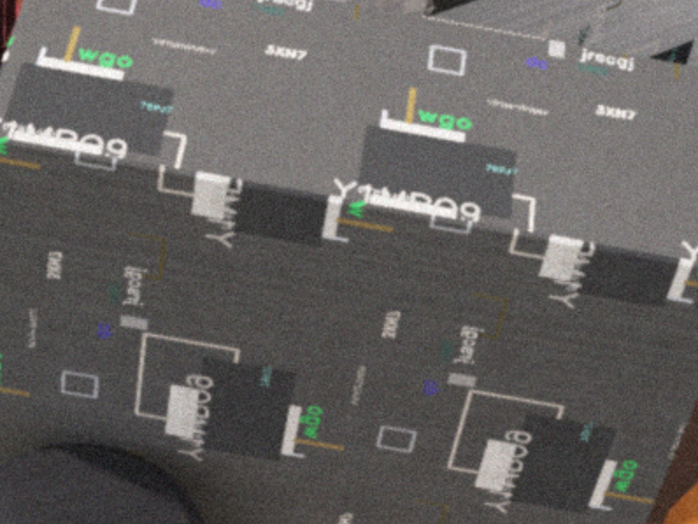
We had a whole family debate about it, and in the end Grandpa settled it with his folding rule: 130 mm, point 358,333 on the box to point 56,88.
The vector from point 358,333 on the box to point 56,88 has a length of 130 mm.
